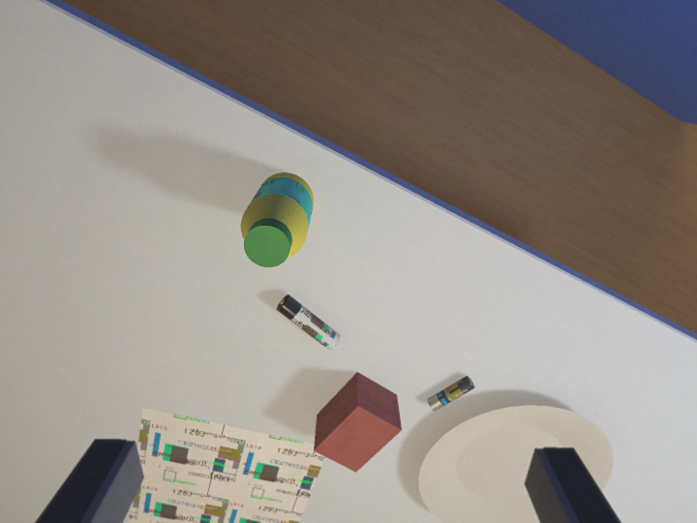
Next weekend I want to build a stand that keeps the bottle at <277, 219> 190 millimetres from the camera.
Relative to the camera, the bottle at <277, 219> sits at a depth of 291 millimetres.
